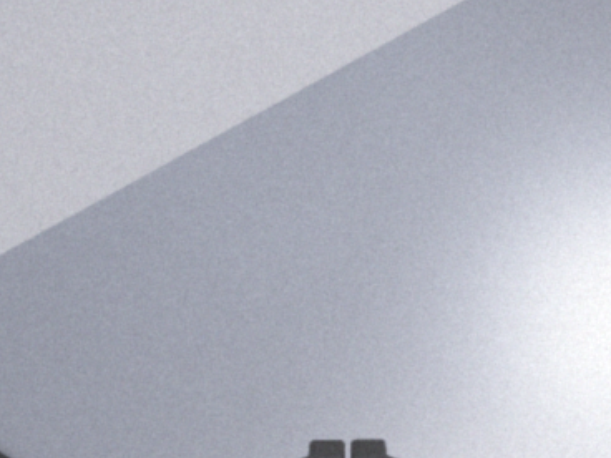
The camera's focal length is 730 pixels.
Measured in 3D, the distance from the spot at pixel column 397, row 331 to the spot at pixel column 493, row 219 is 41mm.
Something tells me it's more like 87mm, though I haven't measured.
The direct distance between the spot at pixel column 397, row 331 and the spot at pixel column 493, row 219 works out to 41mm.
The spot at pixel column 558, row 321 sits 176mm from the camera.
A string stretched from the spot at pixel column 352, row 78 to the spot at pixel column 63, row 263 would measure 107mm.
